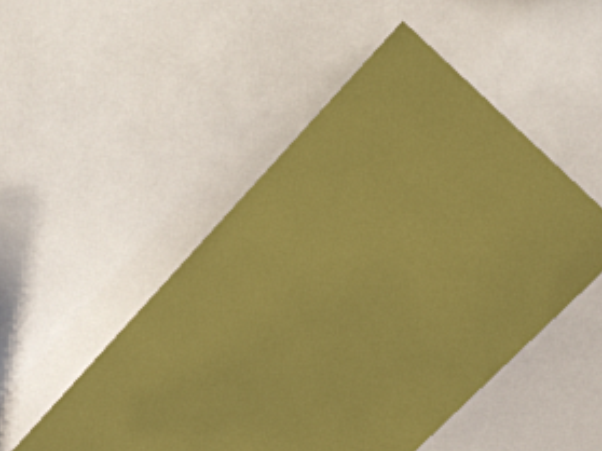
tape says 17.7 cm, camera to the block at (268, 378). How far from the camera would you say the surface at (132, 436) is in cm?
The camera is 18.1 cm from the surface at (132, 436).
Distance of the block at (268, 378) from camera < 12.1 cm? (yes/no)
No
